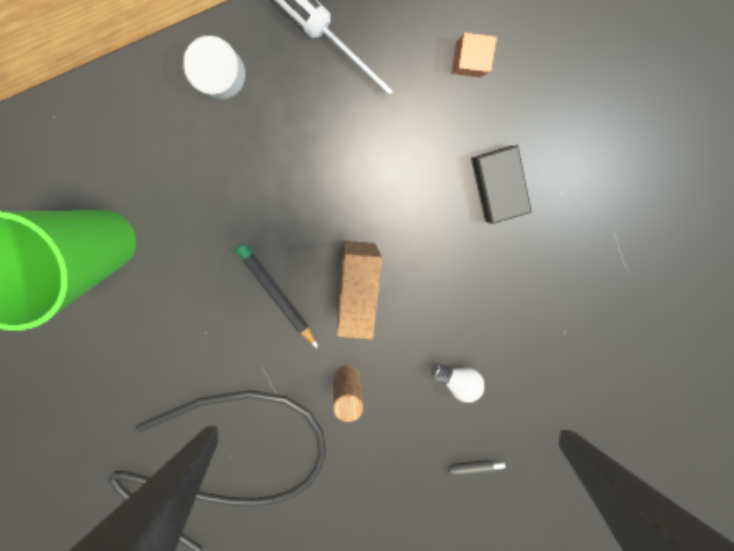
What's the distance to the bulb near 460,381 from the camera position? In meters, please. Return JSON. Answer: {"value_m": 0.377}
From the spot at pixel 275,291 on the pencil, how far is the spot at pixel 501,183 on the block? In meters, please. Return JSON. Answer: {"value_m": 0.194}
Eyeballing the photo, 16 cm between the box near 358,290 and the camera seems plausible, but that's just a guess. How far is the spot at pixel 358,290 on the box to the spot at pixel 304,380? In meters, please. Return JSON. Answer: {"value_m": 0.122}
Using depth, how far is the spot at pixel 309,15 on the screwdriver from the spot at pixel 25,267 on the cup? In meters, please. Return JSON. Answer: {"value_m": 0.257}
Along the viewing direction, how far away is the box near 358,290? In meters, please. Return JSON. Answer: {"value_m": 0.316}
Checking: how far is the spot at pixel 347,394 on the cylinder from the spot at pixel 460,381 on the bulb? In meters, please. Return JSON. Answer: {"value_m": 0.098}
